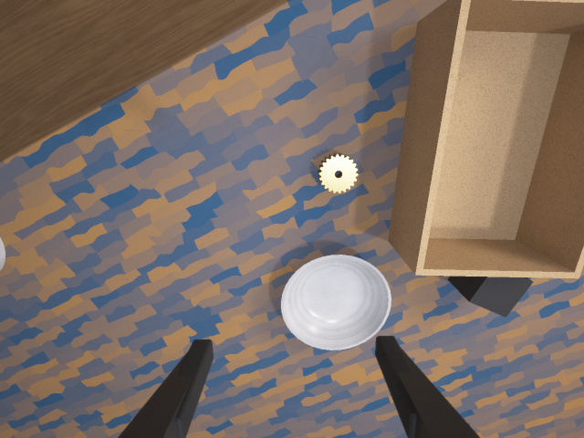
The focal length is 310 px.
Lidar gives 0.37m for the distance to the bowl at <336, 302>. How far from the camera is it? 0.37m
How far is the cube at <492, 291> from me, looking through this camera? 0.32m
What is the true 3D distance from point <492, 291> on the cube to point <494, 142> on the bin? 0.15m
